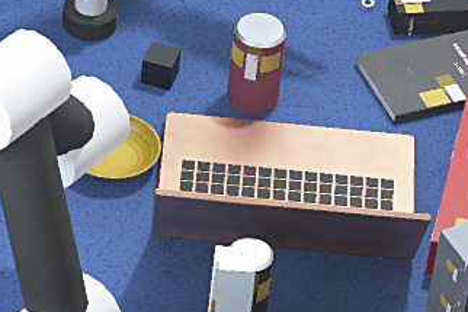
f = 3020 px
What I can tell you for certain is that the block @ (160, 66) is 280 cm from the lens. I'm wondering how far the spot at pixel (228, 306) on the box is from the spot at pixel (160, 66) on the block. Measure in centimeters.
38 centimetres.
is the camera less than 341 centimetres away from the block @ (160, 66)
Yep.
